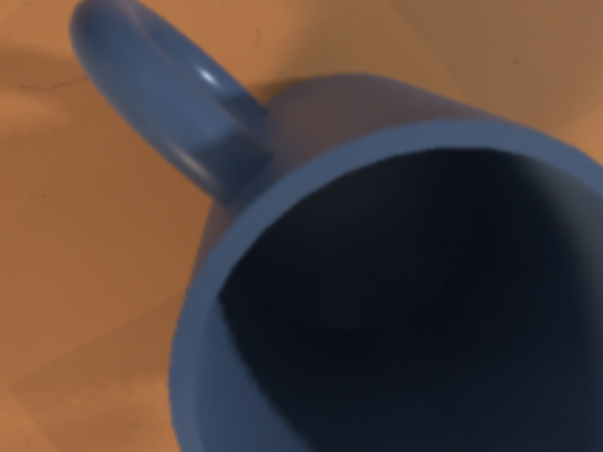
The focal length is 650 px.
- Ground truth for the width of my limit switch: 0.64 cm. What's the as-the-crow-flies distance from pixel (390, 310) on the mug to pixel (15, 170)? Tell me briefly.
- Straight line: 10.2 cm.
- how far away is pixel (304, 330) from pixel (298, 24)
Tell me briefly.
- It comes to 7.4 cm.
